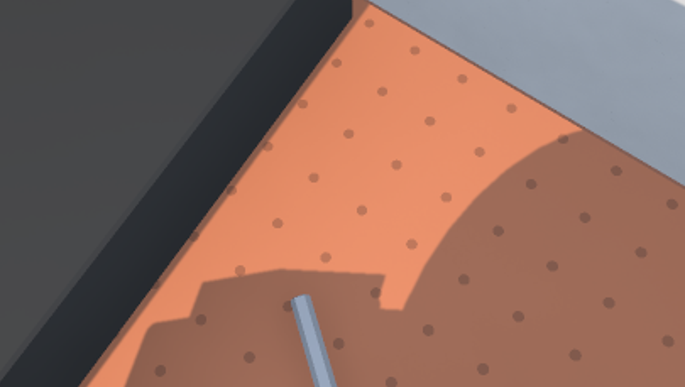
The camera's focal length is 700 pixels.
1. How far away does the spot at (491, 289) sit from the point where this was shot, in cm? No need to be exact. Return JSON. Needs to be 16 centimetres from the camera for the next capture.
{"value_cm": 15}
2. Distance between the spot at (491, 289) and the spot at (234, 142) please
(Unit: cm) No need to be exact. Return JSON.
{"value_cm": 6}
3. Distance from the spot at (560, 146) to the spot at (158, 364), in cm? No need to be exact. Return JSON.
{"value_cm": 10}
